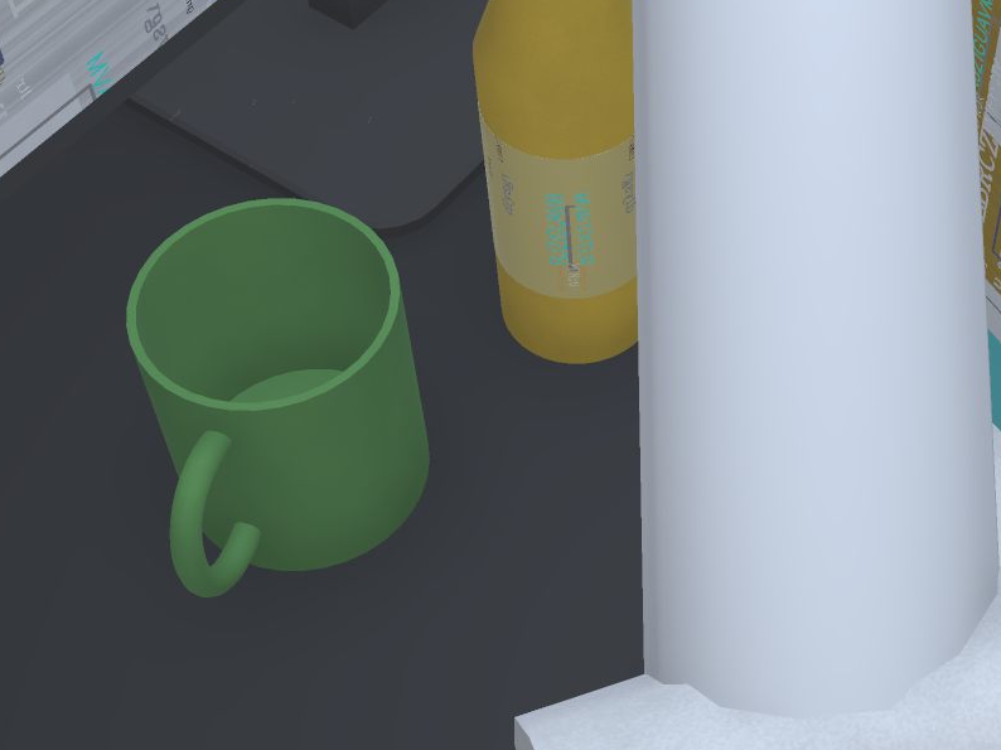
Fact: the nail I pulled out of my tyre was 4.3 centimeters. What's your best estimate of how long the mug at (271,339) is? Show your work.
Distance from the camera ≈ 67.4 cm
Edge pixels: (243, 203), (315, 569)
Span in pixels = √((315 - 243)² + (569 - 203)²) = 373 px
Focal length ≈ 1970 px
Physical span = distance from the camera · span in pixels / focal length = 67.4 · 373 / 1970 = 12.8 cm
